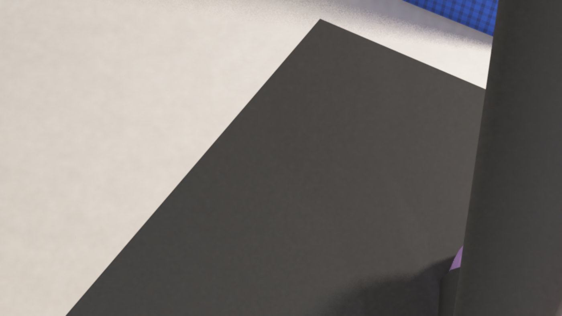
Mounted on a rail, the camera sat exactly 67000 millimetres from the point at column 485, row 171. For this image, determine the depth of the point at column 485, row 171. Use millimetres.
That 67000 millimetres doesn't fit this picture. I'd estimate 269 millimetres.
